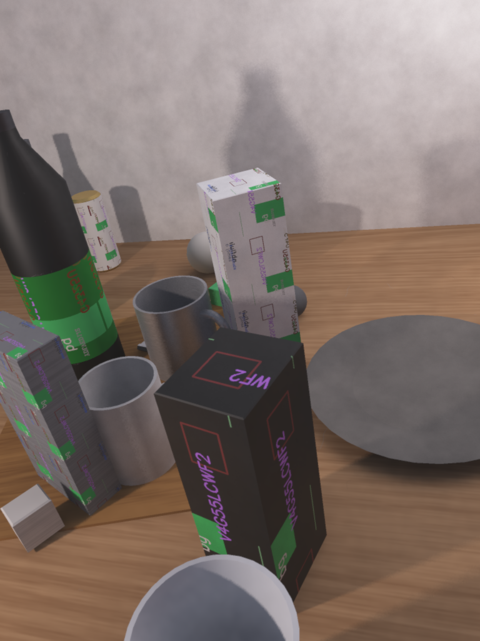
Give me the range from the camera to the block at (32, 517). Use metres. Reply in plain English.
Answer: Roughly 0.438 m from the viewpoint.
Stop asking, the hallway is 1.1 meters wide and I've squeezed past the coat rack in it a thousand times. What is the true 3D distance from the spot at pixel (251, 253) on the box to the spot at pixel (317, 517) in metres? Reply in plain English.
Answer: About 0.256 m, straight-line.
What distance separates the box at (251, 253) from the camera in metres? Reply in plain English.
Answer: That's 0.526 m.
